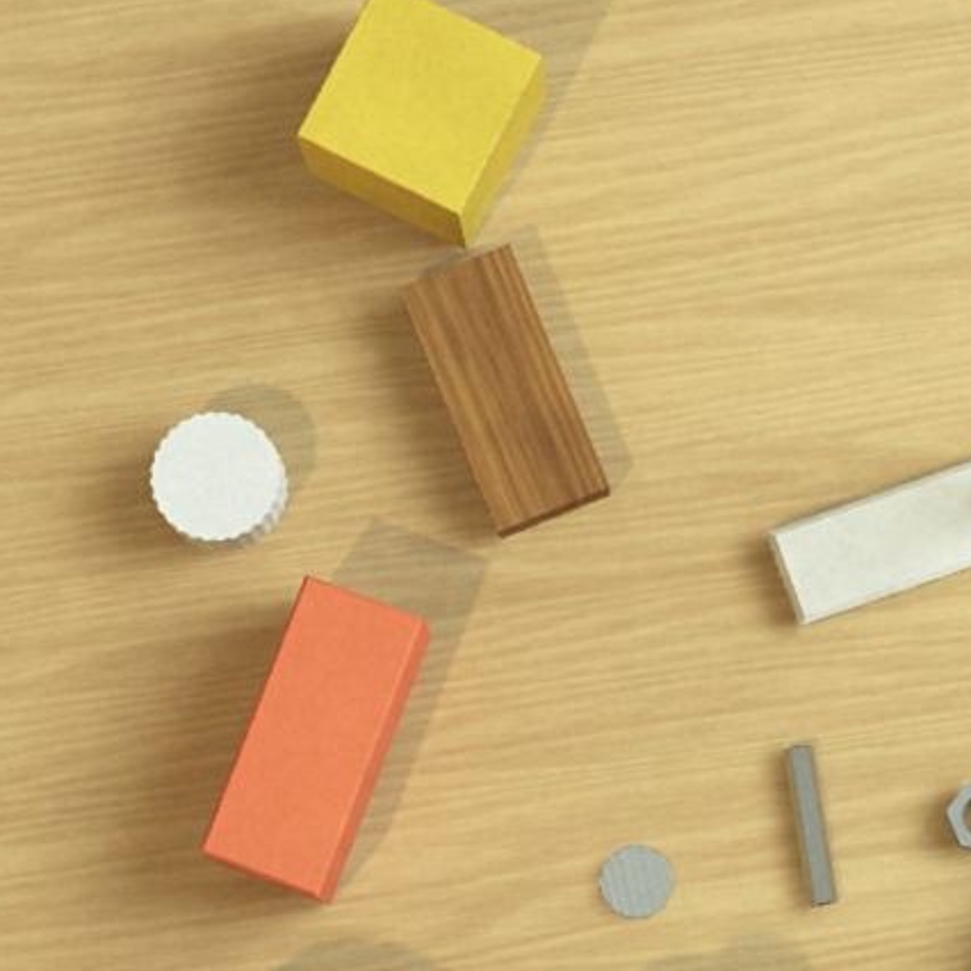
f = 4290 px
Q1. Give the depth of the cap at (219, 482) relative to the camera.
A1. 4.3 ft

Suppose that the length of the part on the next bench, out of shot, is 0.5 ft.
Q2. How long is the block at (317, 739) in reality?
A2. 0.3 ft

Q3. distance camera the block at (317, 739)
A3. 4.1 ft

